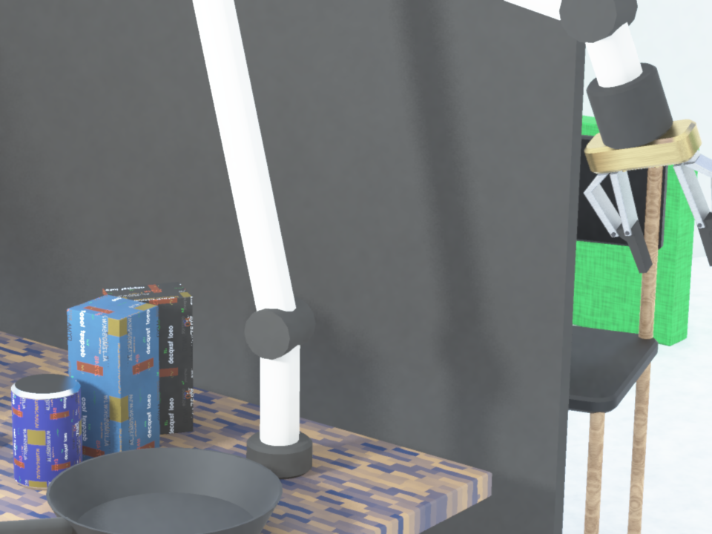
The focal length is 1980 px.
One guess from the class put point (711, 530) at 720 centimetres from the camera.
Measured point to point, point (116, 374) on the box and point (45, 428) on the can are 10 centimetres apart.
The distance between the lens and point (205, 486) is 212 centimetres.
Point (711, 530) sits 415 centimetres from the camera.
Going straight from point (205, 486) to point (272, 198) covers 32 centimetres.
